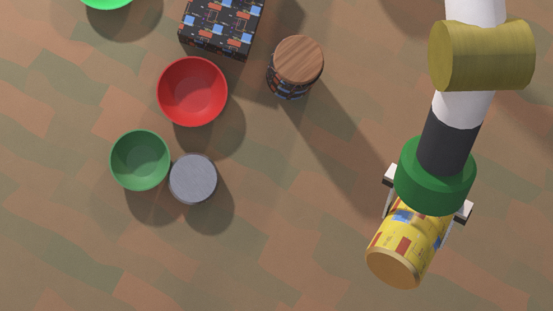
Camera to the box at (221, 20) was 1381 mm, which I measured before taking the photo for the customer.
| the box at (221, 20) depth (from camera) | 1381 mm. |
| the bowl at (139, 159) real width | 133 mm. |
